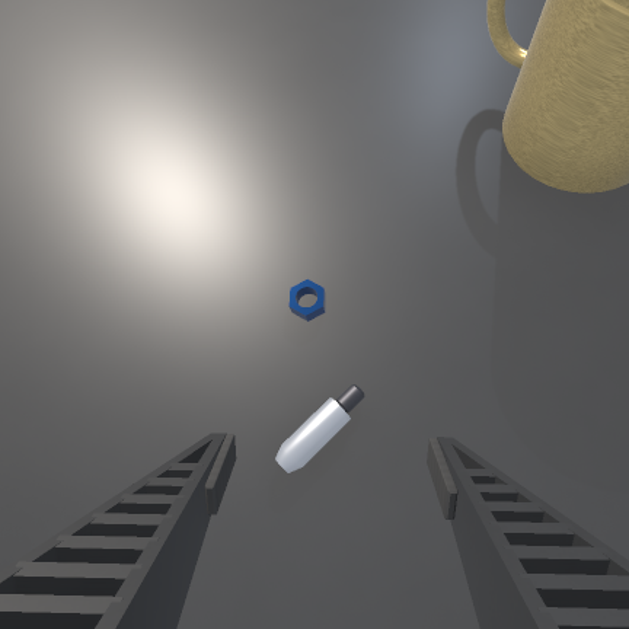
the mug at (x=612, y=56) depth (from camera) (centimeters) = 19.3
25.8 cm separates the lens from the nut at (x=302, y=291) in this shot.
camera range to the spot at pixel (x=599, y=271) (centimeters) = 24.7
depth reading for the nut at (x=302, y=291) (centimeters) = 25.8
